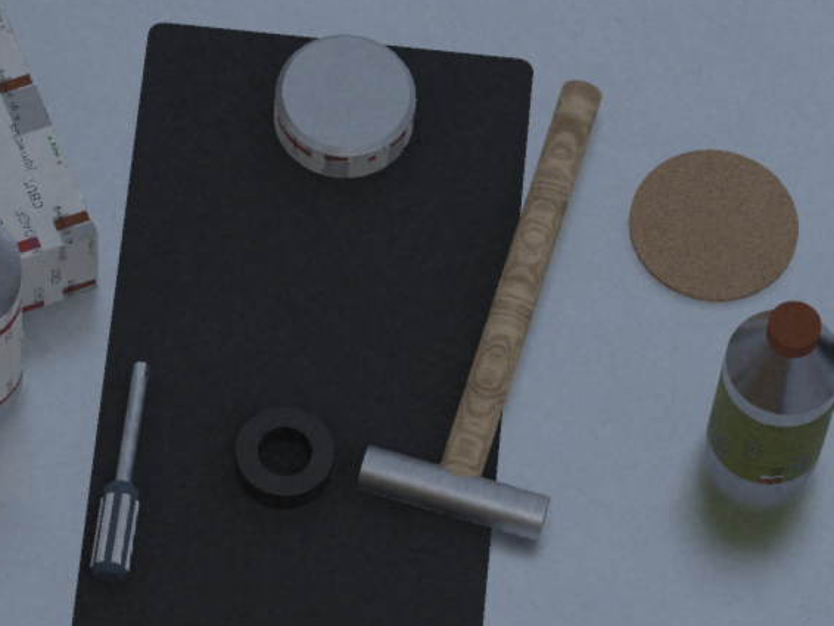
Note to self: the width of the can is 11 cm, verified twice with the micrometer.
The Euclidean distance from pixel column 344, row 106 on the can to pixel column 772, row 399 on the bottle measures 45 cm.
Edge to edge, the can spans 11 cm.
